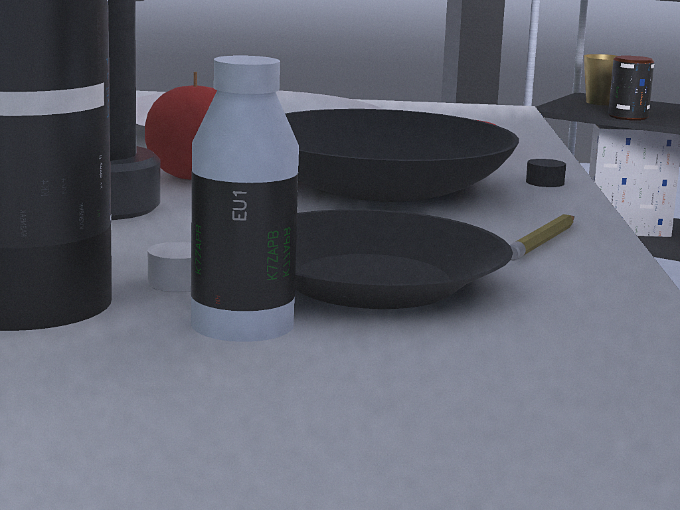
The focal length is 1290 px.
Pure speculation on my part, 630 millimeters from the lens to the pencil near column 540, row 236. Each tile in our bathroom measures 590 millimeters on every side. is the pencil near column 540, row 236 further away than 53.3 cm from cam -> yes
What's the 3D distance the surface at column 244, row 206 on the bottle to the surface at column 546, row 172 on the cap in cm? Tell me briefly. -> 39.7 cm or so.
